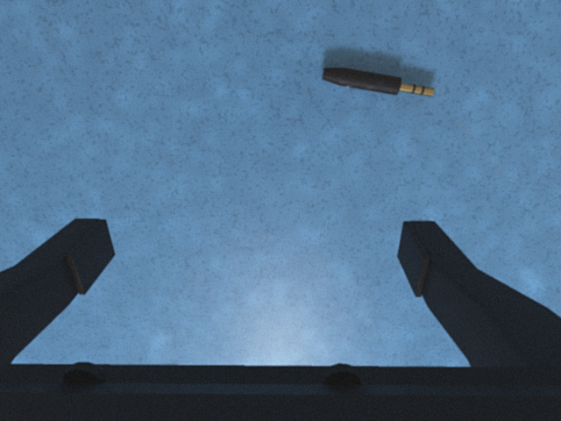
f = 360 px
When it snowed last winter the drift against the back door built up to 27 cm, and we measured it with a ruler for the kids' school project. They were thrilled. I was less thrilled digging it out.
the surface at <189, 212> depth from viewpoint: 16.8 cm.
